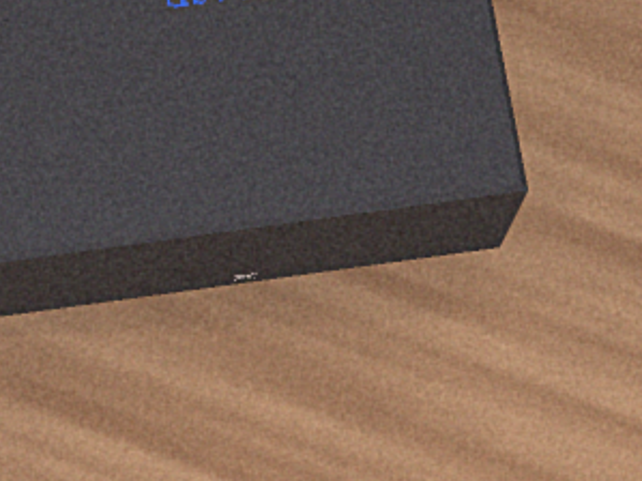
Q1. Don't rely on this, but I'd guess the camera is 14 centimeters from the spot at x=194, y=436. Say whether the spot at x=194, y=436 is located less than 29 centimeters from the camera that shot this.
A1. no

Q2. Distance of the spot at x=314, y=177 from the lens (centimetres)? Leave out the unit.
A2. 37.6

